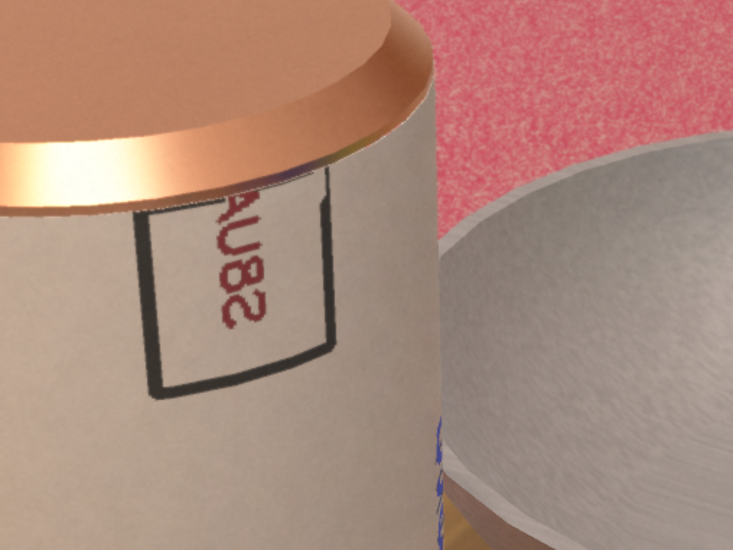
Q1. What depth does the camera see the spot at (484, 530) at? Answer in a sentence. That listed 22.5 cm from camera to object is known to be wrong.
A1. It's roughly 30.8 cm from the lens.

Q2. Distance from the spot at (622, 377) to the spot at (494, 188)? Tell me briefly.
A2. 213.3 cm or so.

